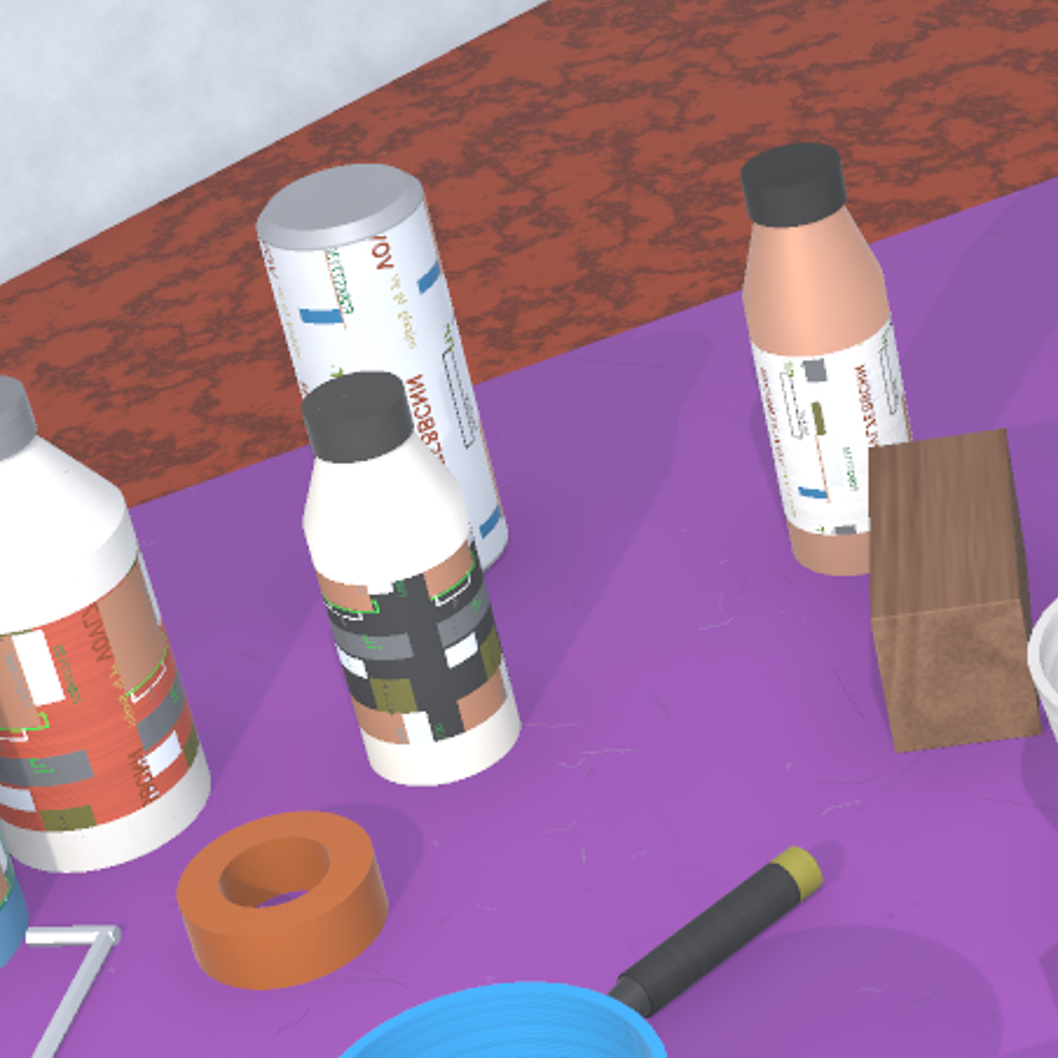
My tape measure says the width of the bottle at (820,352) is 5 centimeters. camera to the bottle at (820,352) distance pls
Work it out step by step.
True size = 5.0 cm (as stated)
Edges: (756, 372), (894, 346)
Size in the image = √((894 − 756)² + (372 − 346)²) = 140 px
Focal length ≈ 3390 px
Distance from the camera = focal length × true size ÷ size in the image = 3390 × 5.0 ÷ 140 = 121.1 cm
